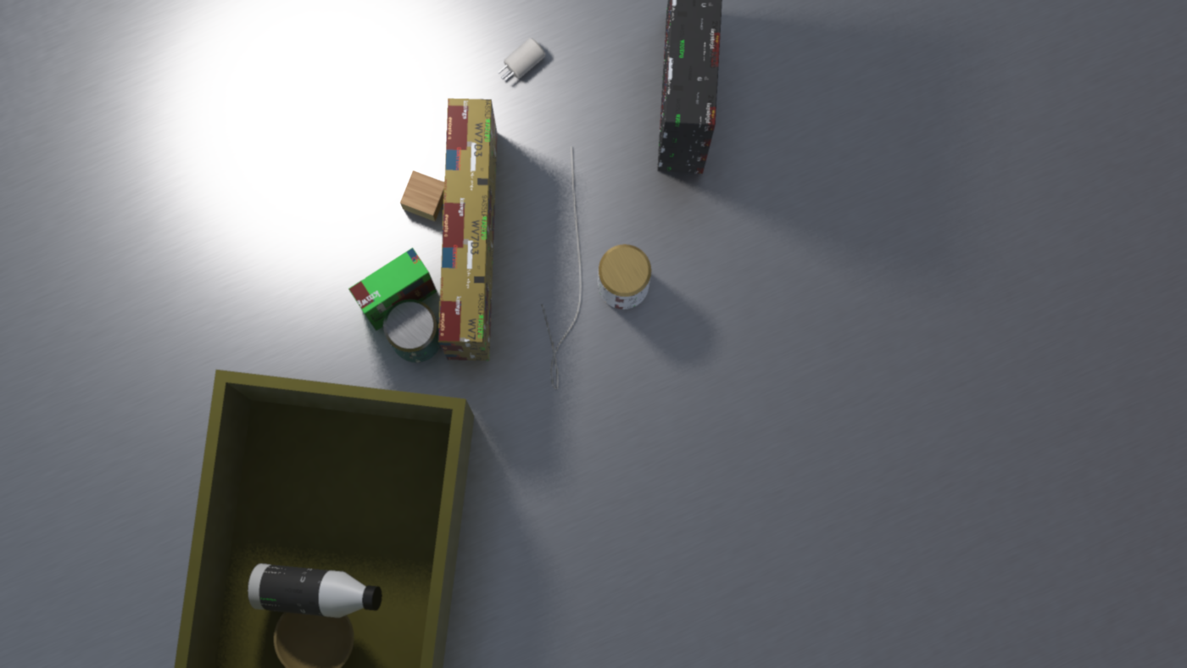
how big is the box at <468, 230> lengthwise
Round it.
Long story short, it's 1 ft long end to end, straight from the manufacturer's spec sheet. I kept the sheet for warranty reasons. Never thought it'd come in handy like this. 1 ft
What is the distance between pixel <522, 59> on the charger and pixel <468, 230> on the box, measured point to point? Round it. 1 ft
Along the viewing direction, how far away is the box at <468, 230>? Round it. 9 ft
